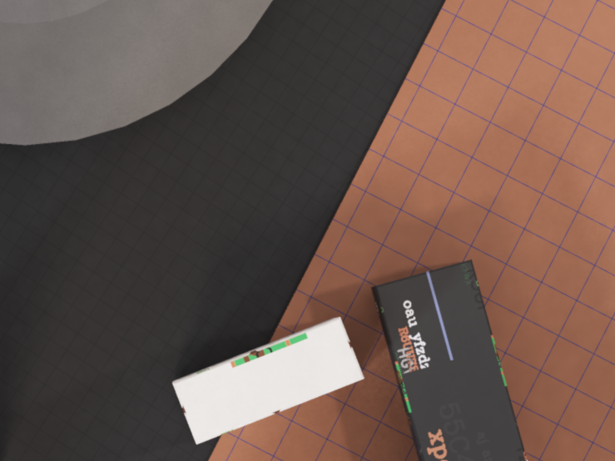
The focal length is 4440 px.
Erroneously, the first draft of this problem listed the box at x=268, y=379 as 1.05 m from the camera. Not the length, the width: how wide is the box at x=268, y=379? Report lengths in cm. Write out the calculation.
Distance ~ 180.9 cm
Edges: (255, 348), (280, 411)
Size in pixels = sqrt((280 - 255)**2 + (411 - 348)**2) = 68 px
Actual size = distance * size in pixels / focal length = 180.9 * 68 / 4440 = 2.8 cm
